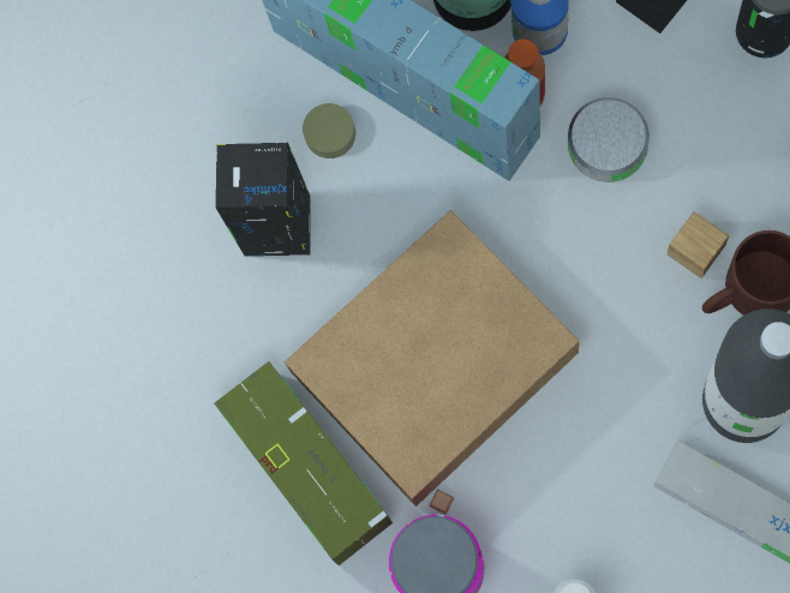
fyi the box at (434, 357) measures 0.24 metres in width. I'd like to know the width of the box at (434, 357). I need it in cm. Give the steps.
True size = 24.0 cm, as given
There's nothing to calculate: the width is 24.0 cm.
